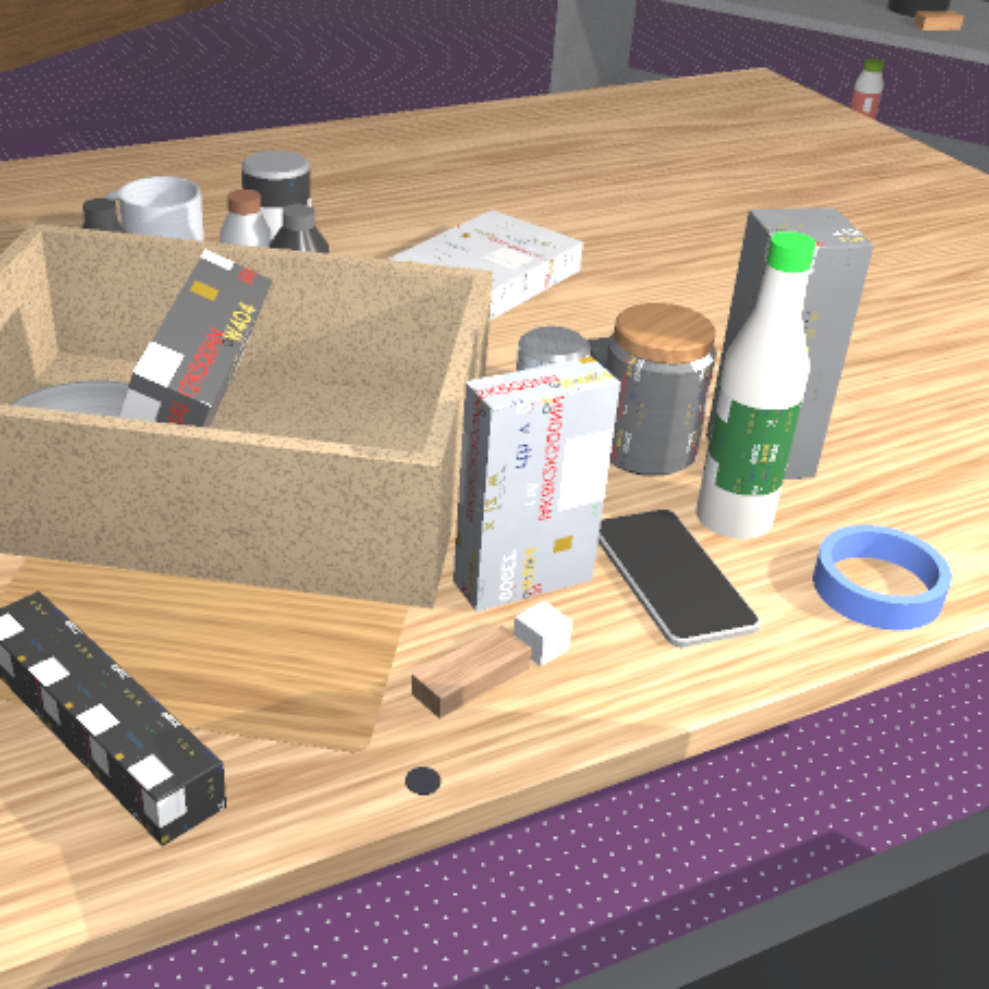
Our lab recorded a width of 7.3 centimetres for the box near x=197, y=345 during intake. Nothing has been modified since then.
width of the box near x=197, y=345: 7.3 centimetres
